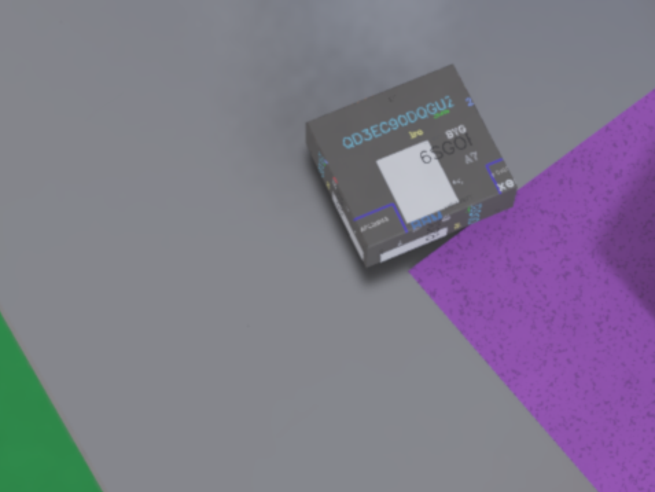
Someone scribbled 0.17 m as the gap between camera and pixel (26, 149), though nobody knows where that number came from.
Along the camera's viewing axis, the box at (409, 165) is 1.105 m out.
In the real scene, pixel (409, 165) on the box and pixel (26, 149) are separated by 0.199 m, point to point.
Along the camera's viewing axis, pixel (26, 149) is 1.137 m out.
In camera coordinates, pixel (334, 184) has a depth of 1.107 m.
